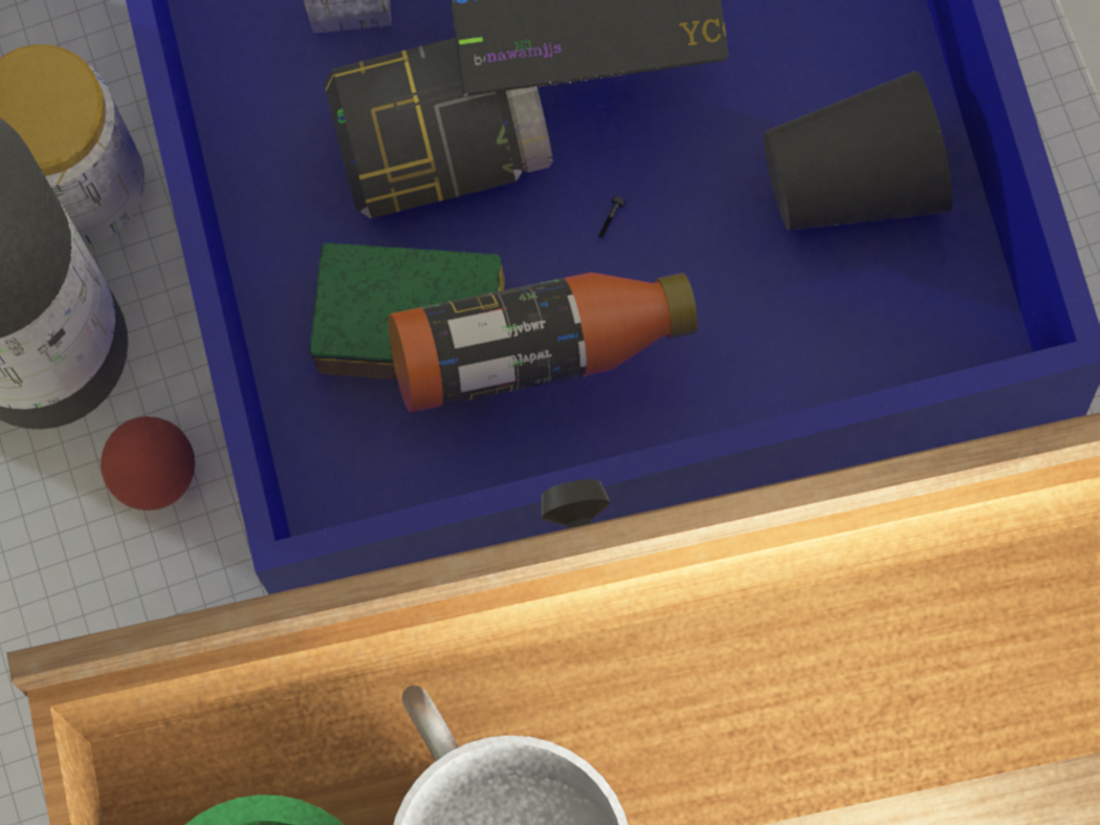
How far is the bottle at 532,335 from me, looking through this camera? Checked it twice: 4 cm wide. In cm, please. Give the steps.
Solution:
True size ≈ 4.0 cm (as stated)
Edge pixels: (534, 285), (554, 382)
Apparent size = √((554 − 534)² + (382 − 285)²) = 99 px
Focal length ≈ 3250 px
Depth = focal length × true size ÷ apparent size = 3250 × 4.0 ÷ 99 = 131.3 cm
